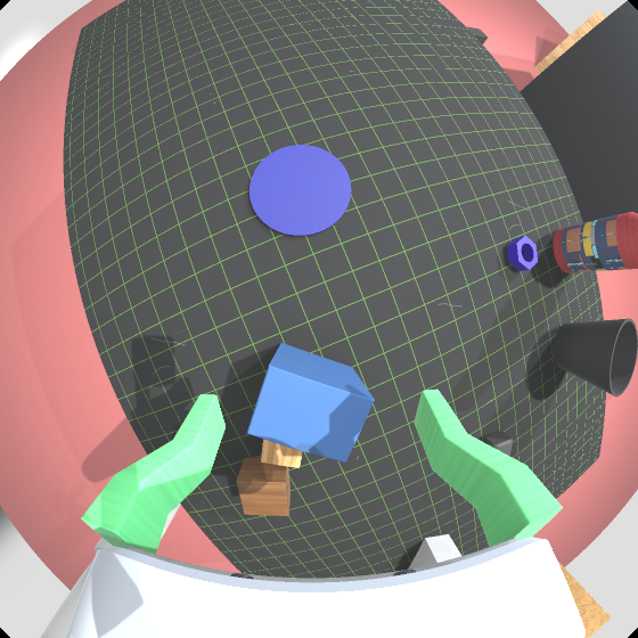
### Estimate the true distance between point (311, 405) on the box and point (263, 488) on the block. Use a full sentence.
The direct distance between point (311, 405) on the box and point (263, 488) on the block works out to 11.4 cm.

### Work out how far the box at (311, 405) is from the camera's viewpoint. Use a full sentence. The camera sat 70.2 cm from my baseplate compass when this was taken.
The camera sees the box at (311, 405) at a depth of 15.7 cm.

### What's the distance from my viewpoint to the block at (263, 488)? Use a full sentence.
The distance from the camera to the block at (263, 488) is 20.3 cm.

